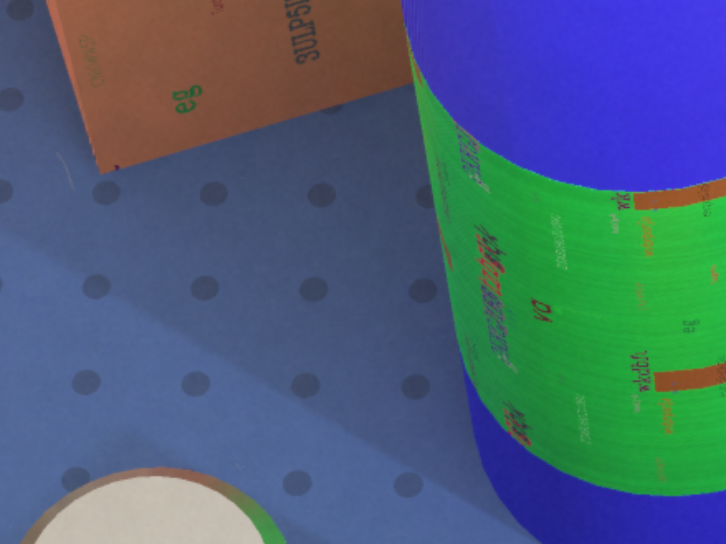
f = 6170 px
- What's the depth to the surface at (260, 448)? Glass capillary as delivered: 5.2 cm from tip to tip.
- roughly 126 cm
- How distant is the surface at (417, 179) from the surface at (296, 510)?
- roughly 8 cm
